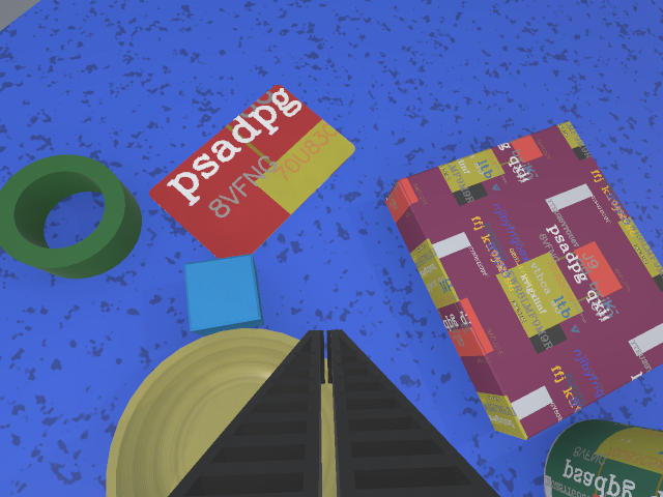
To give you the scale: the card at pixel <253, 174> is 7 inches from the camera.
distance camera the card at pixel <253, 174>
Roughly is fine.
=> 7 inches
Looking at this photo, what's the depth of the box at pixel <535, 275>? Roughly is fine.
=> 6 inches
